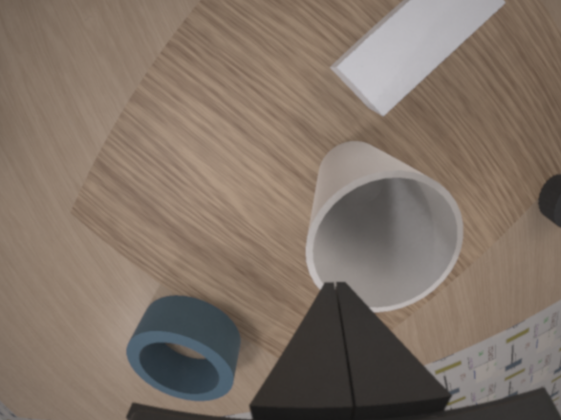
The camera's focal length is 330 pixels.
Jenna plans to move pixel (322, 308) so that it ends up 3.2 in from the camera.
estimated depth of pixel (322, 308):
4.2 in
